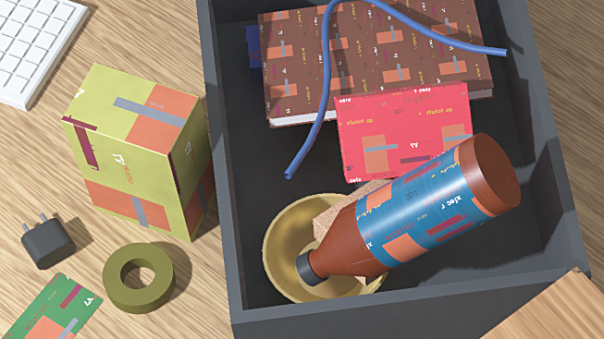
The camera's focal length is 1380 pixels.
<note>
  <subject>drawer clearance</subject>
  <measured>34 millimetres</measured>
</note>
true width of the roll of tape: 64 millimetres
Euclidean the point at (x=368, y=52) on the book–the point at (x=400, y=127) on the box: 135 millimetres
